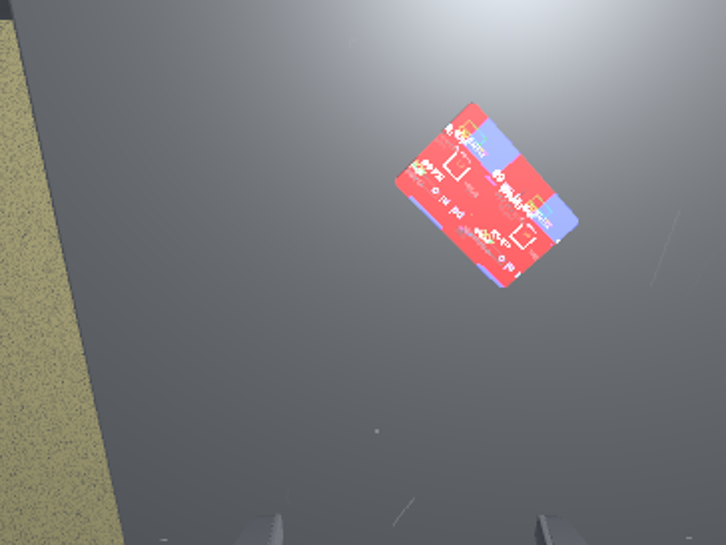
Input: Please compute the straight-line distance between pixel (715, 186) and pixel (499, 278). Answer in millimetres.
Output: 119
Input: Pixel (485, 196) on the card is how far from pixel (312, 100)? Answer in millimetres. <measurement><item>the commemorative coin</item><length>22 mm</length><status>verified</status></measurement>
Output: 98
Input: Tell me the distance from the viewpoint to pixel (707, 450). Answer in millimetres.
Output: 394
